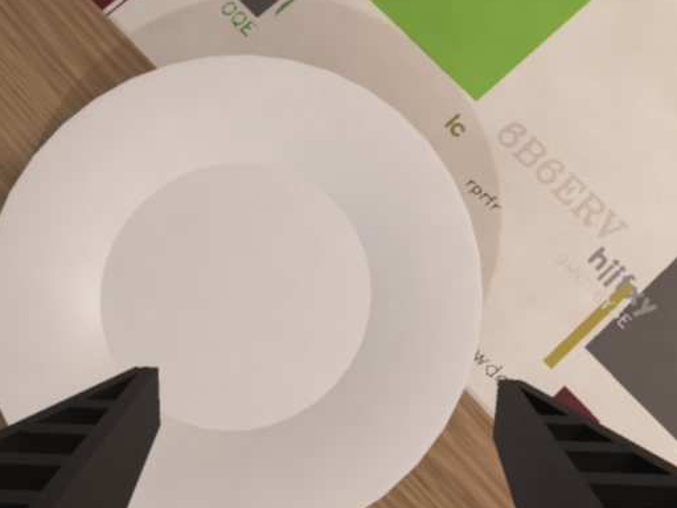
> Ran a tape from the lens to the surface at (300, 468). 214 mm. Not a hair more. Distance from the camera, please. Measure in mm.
214 mm
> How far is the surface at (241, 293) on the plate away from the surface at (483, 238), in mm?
roughly 80 mm
